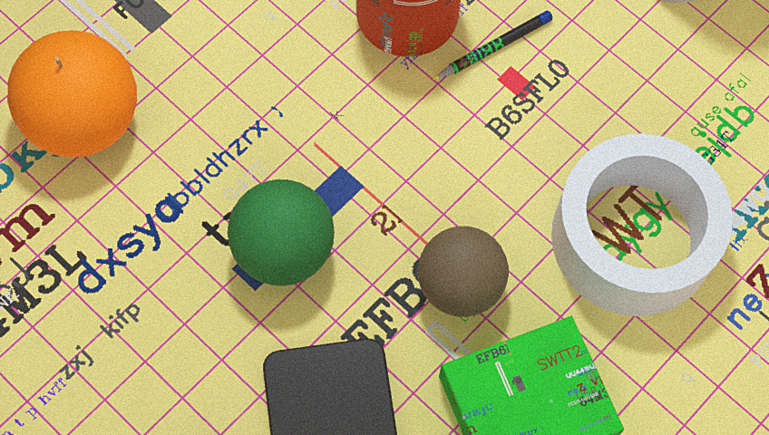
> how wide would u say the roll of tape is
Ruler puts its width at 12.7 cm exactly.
12.7 cm.
